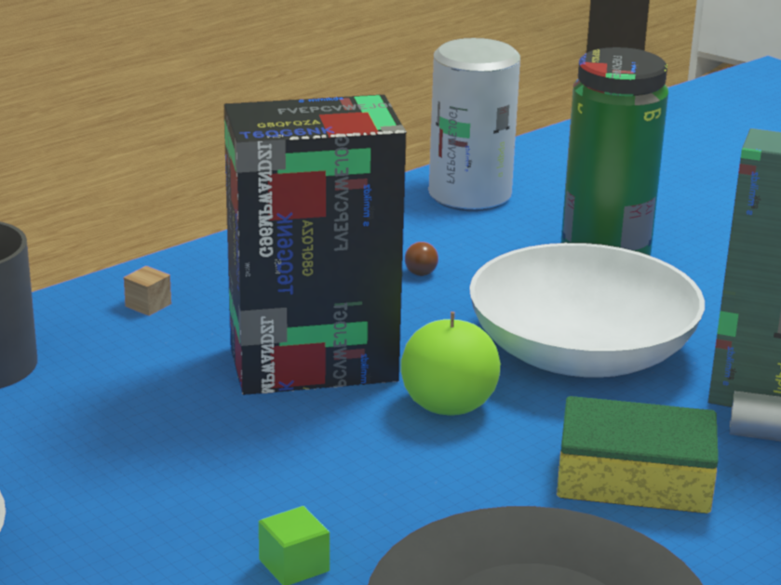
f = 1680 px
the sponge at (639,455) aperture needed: 8.7 cm
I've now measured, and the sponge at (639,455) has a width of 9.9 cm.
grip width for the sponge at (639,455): 9.9 cm
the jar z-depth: 133.1 cm
